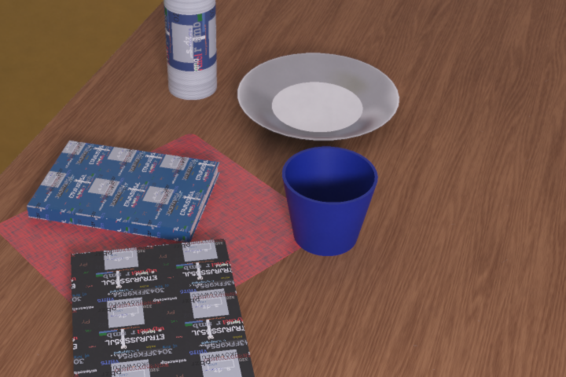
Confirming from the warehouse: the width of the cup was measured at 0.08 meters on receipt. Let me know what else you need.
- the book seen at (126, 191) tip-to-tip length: 0.17 meters.
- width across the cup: 0.08 meters.
